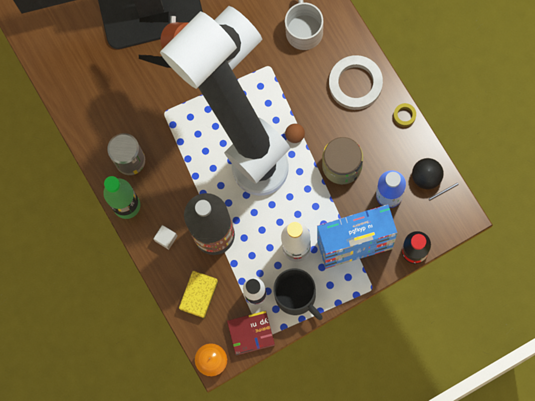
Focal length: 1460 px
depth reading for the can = 10 ft
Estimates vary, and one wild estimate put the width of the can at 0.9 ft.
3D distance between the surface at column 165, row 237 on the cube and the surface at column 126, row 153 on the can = 0.7 ft
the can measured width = 0.2 ft
